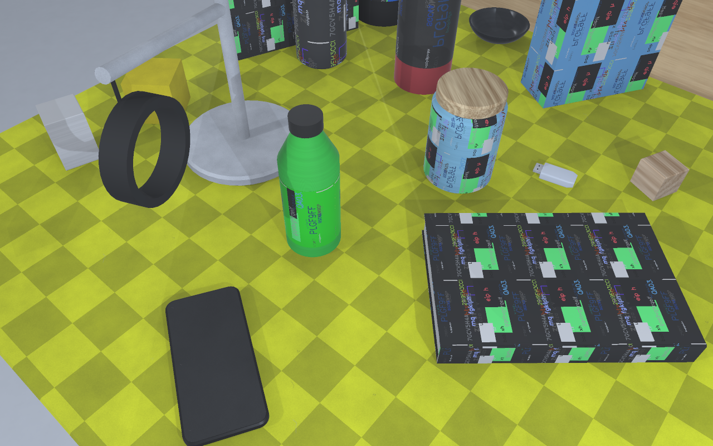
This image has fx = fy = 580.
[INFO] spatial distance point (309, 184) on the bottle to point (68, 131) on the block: 31.1 centimetres
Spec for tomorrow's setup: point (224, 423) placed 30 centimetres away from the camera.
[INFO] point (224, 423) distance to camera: 46.3 centimetres
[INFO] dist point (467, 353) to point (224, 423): 20.8 centimetres
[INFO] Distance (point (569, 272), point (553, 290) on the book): 2.8 centimetres
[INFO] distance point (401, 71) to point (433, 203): 22 centimetres
